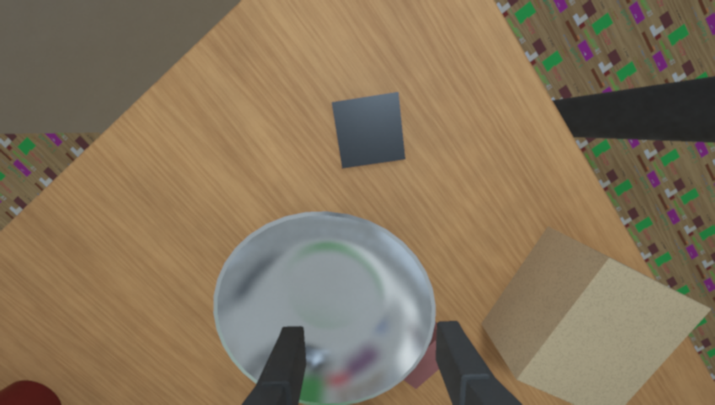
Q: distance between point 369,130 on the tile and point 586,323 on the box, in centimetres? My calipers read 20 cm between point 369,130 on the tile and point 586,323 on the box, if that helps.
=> 20
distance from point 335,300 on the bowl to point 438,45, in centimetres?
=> 22.2
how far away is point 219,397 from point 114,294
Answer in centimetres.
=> 14.2
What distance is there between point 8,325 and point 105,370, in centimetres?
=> 9.5
